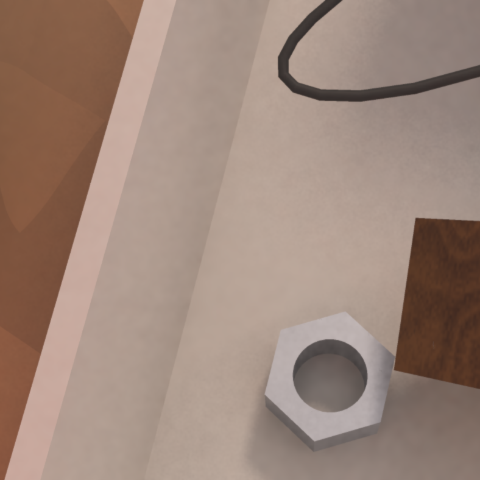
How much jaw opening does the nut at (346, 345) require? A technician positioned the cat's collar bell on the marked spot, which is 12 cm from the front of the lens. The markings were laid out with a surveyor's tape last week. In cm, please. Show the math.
Depth ≈ 47.9 cm
Edge pixels: (272, 367), (386, 395)
Size in pixels = √((386 - 272)² + (395 - 367)²) = 117 px
Focal length ≈ 1470 px
True size = depth · size in pixels / focal length = 47.9 · 117 / 1470 = 3.8 cm
